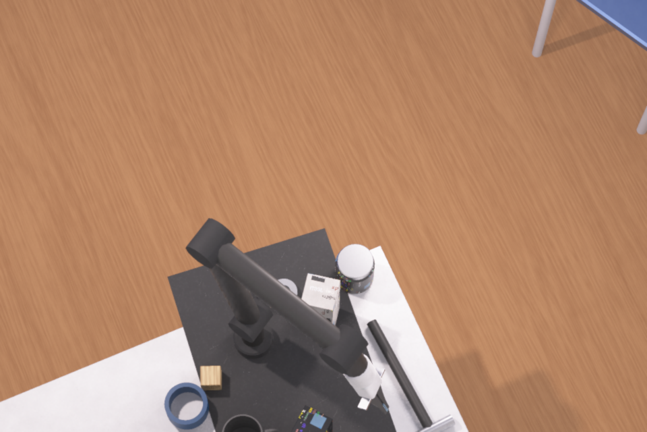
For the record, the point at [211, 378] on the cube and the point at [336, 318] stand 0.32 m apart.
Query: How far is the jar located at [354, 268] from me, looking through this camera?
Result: The jar located at [354, 268] sits 3.58 m from the camera.
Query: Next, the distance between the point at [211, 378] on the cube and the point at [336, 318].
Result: The segment joining the point at [211, 378] on the cube and the point at [336, 318] has a length of 0.32 m.
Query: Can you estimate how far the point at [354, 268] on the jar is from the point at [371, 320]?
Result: Straight-line distance, the point at [354, 268] on the jar to the point at [371, 320]: 0.13 m.
